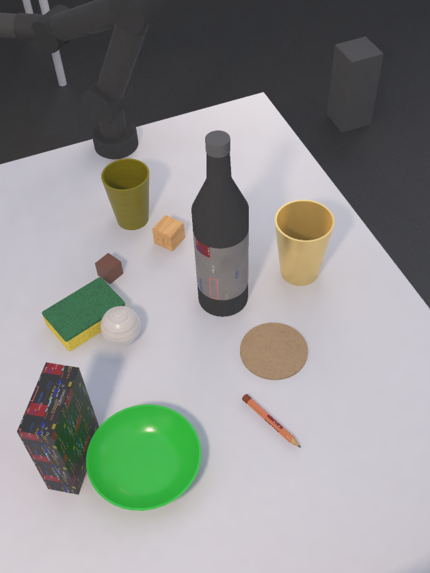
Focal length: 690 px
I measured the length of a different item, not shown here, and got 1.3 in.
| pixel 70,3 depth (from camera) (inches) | 112.7 |
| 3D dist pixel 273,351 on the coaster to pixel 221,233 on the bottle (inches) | 7.8 |
